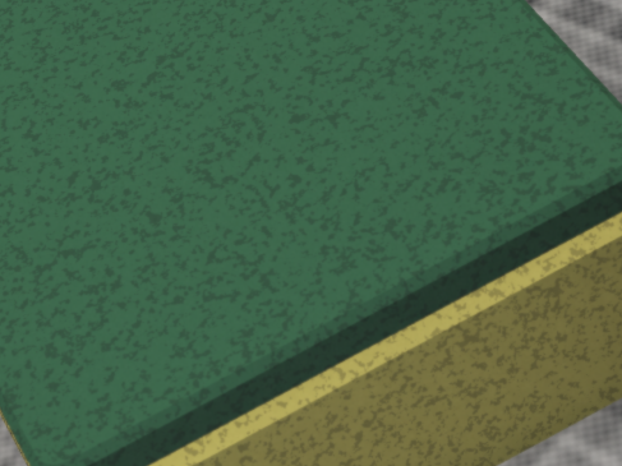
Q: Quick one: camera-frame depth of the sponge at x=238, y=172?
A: 32.7cm
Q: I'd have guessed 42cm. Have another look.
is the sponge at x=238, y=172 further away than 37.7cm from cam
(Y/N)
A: N
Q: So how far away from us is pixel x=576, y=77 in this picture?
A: 32.3cm
